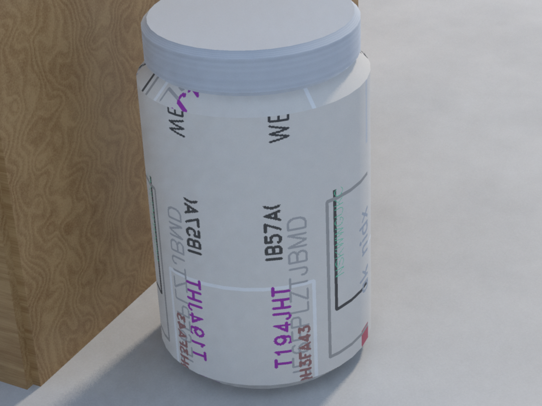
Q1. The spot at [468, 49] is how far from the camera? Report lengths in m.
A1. ~0.71 m

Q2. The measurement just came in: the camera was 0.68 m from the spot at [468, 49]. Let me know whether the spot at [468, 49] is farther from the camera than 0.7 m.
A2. nope

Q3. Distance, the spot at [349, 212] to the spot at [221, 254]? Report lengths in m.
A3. ~0.04 m

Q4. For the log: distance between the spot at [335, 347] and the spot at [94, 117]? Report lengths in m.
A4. ~0.11 m

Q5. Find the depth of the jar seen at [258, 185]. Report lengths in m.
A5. ~0.38 m

